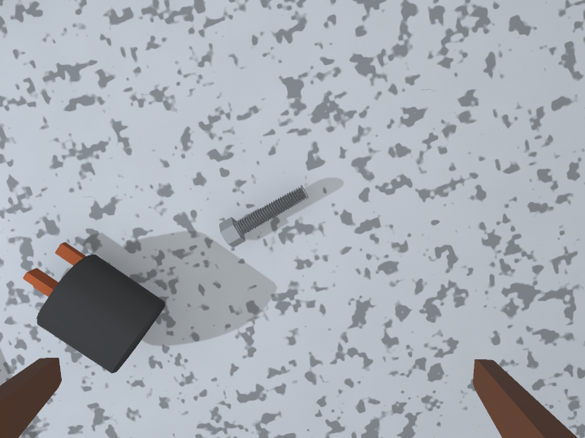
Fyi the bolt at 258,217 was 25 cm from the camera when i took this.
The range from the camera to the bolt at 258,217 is 25 cm.
